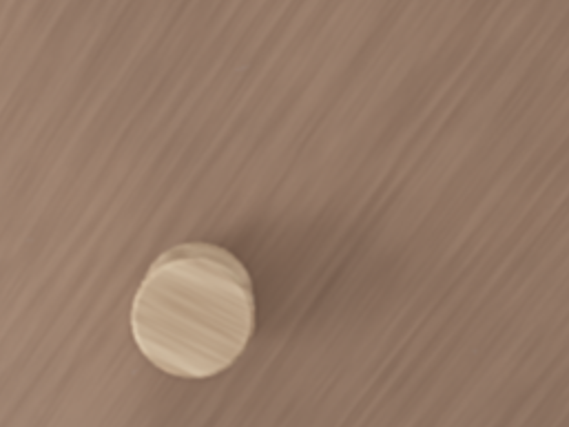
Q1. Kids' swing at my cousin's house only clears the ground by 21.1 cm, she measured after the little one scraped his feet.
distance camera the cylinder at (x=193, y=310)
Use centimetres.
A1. Roughly 22.6 cm.

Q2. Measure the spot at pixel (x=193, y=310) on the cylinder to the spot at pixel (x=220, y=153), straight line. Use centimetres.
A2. Roughly 5.1 cm.

